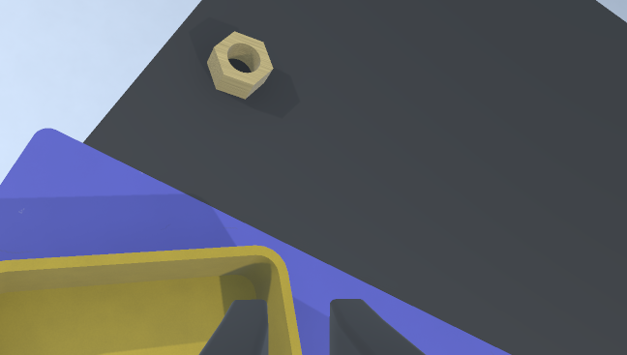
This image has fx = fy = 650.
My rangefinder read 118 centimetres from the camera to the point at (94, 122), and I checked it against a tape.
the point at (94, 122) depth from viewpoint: 118 centimetres
